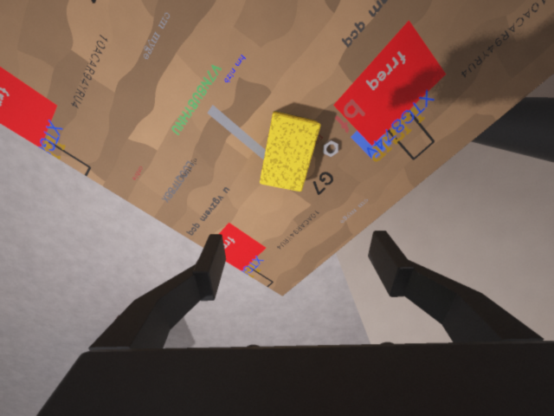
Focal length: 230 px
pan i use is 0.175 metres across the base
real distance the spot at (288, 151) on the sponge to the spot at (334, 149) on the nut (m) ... 0.074
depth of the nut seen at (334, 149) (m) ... 0.316
